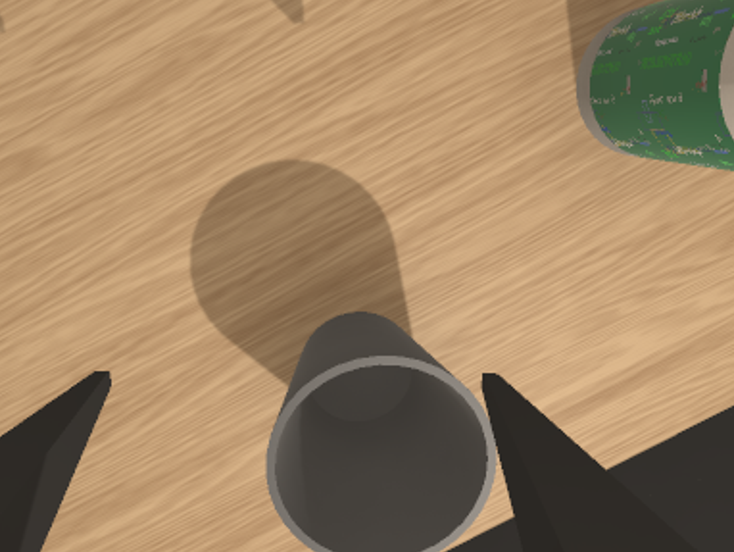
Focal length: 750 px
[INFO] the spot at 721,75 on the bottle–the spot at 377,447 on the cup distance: 18.9 centimetres
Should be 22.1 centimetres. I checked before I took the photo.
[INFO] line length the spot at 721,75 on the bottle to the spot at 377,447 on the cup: 22.1 centimetres
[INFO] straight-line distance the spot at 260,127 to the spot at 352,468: 16.8 centimetres
